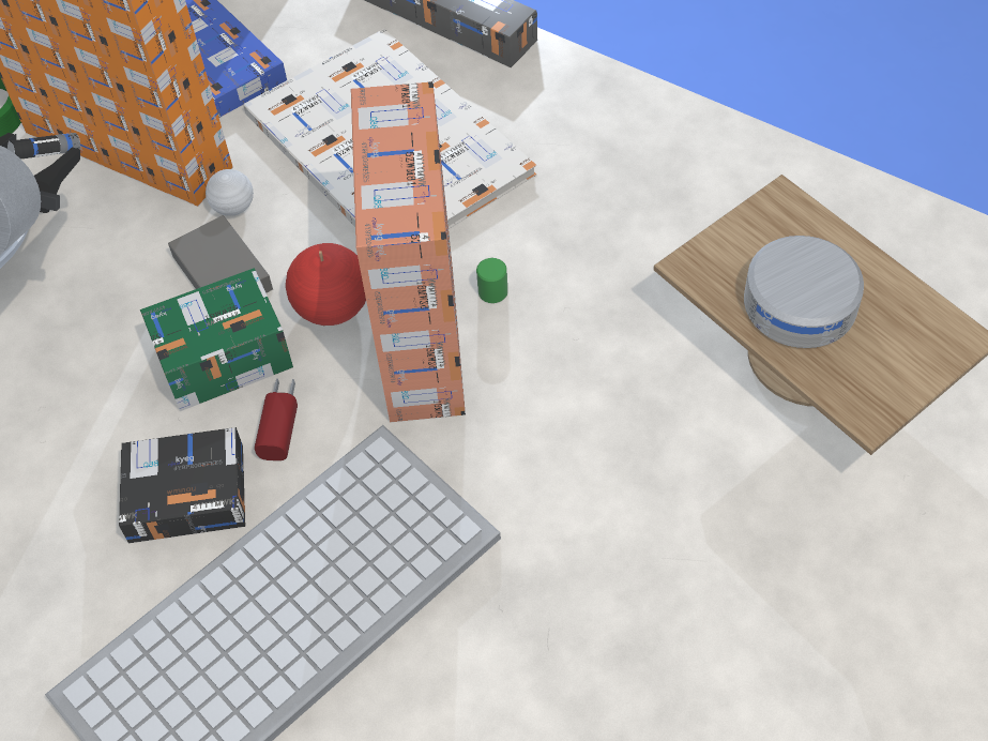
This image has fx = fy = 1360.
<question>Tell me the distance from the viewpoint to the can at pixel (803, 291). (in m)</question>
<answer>0.989</answer>
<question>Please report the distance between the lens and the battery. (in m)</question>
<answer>1.004</answer>
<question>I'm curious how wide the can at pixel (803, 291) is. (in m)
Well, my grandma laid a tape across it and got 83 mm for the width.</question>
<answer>0.083</answer>
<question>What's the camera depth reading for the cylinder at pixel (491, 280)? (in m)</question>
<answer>1.096</answer>
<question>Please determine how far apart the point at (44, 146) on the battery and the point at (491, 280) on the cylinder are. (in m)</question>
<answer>0.354</answer>
